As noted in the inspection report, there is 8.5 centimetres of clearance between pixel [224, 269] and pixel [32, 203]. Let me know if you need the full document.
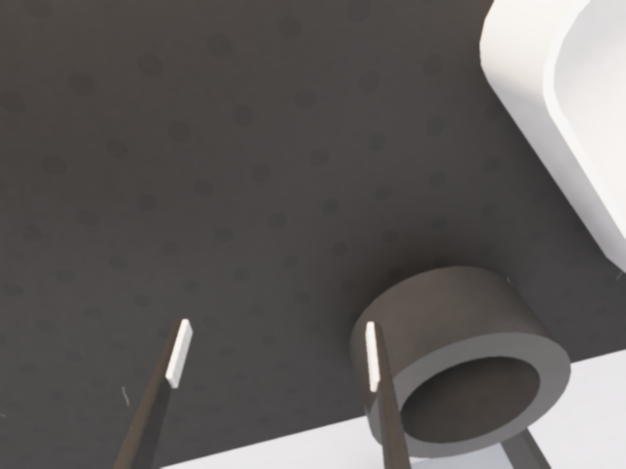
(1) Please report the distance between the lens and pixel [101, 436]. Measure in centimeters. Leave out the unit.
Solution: 26.4
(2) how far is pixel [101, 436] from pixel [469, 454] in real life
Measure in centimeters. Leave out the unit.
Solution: 241.7
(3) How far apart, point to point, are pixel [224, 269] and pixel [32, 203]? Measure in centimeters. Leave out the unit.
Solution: 8.5
